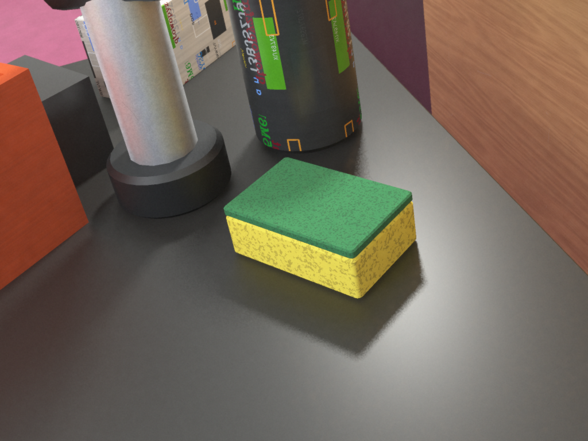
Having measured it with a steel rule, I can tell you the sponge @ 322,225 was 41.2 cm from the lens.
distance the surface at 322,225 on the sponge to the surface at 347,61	14.2 cm
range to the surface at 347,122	52.7 cm
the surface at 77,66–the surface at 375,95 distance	28.6 cm
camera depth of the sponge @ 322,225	41.2 cm
